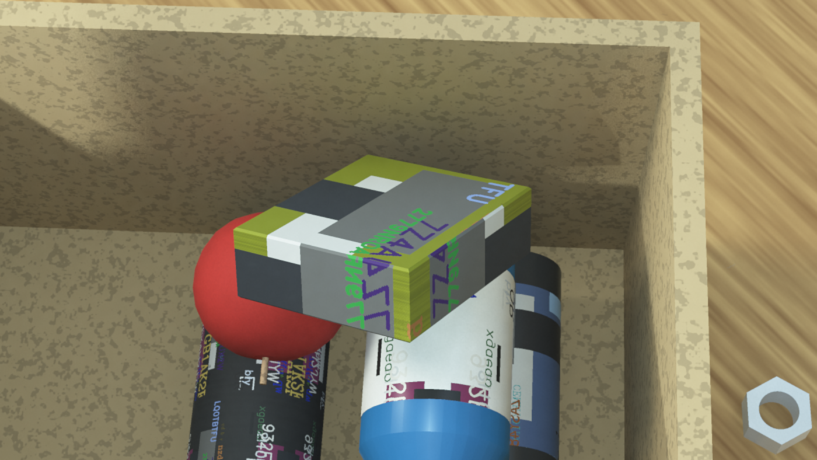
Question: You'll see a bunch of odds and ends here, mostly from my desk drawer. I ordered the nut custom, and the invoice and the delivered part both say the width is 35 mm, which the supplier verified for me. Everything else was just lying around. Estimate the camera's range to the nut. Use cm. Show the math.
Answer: Real size = 3.5 cm (from the question)
Endpoints: (744, 397), (808, 433)
Size in pixels = sqrt((808 - 744)**2 + (433 - 397)**2) = 73 px
Focal length ~ 1580 px
Depth = focal length * real size / size in pixels = 1580 * 3.5 / 73 = 75.8 cm
